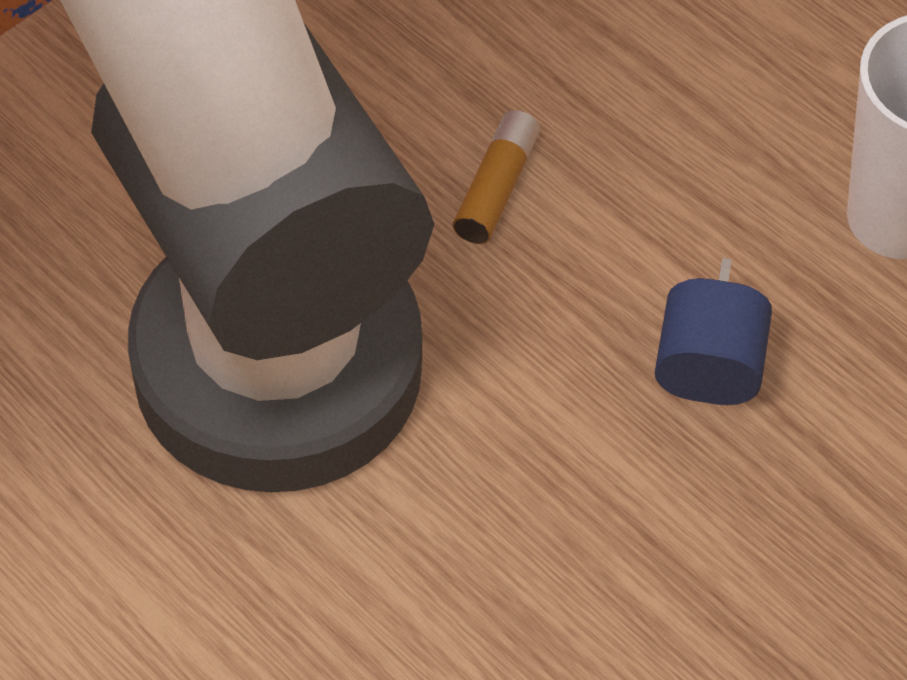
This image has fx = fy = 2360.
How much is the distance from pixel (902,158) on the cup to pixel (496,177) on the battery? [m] 0.18
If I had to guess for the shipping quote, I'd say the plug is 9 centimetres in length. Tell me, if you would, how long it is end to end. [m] 0.062
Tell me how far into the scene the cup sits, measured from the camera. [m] 0.978
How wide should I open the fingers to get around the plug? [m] 0.044
